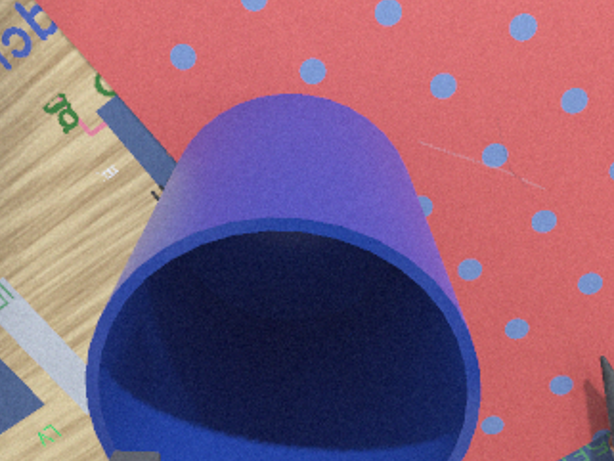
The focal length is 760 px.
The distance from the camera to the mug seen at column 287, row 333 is 28.2 cm.
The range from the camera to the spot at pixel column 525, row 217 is 27.9 cm.
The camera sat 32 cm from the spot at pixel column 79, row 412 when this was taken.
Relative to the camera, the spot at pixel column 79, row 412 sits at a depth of 32 cm.
